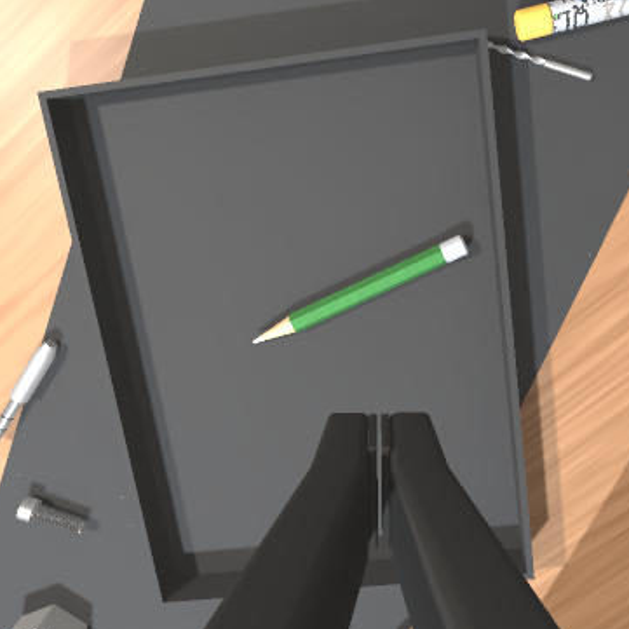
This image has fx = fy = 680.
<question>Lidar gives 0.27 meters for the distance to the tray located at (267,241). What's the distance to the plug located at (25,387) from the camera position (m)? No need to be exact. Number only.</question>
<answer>0.3</answer>
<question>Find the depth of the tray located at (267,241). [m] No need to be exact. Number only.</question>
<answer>0.27</answer>
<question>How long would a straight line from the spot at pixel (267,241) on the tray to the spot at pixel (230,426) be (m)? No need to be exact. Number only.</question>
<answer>0.08</answer>
